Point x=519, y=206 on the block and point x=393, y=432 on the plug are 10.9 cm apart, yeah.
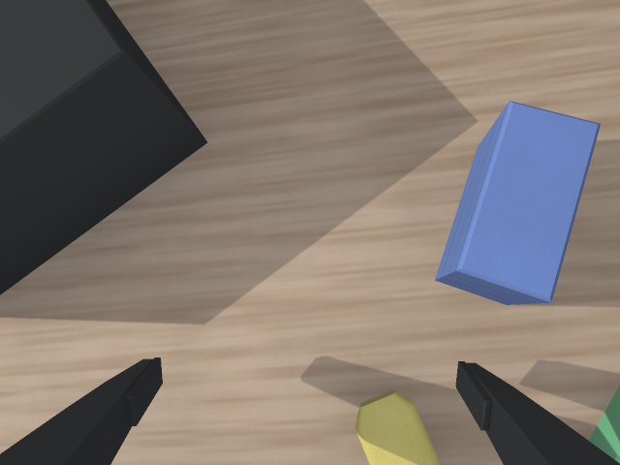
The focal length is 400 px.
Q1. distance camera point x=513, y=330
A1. 19.3 cm

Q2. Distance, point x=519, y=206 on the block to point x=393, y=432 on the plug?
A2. 10.9 cm

